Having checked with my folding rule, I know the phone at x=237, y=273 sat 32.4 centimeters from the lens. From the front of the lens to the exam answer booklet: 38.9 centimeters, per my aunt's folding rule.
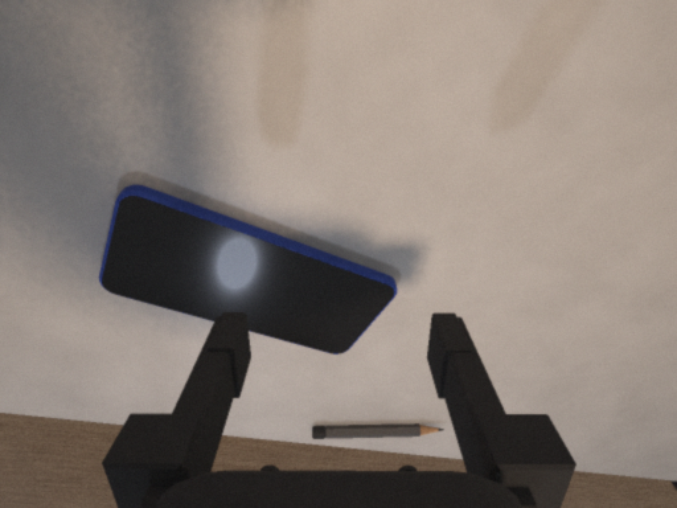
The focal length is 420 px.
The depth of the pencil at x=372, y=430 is 50.7 centimeters.
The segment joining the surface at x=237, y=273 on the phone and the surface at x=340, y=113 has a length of 14.5 centimeters.
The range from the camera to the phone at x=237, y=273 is 32.4 centimeters.
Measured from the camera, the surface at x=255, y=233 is 30.2 centimeters away.
